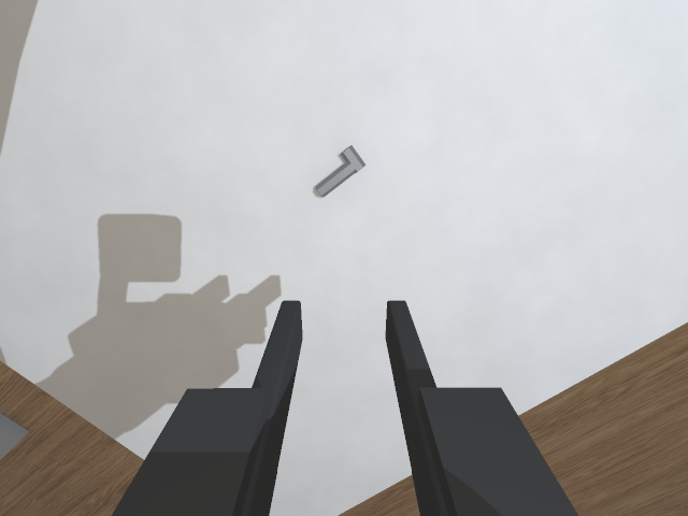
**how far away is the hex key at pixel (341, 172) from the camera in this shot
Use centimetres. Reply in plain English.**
The range from the camera to the hex key at pixel (341, 172) is 23.2 centimeters.

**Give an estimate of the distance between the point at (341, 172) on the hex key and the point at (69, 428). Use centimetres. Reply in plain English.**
Between the point at (341, 172) on the hex key and the point at (69, 428), the distance is 158.9 centimeters.

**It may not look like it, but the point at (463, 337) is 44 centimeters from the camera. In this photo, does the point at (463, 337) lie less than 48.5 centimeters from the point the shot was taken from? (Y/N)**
Y

